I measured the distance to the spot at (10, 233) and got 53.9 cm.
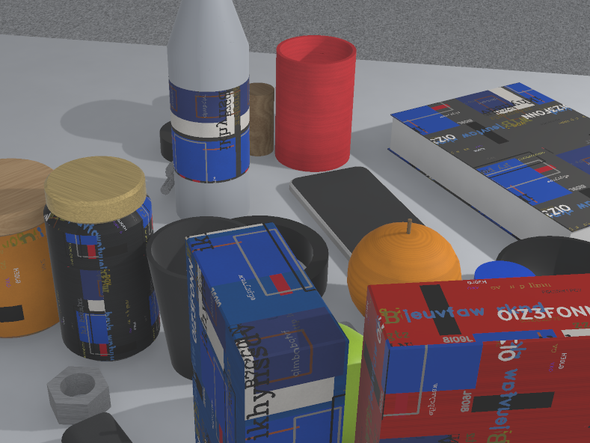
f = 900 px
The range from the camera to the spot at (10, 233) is 53.9 cm.
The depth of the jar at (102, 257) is 51.6 cm.
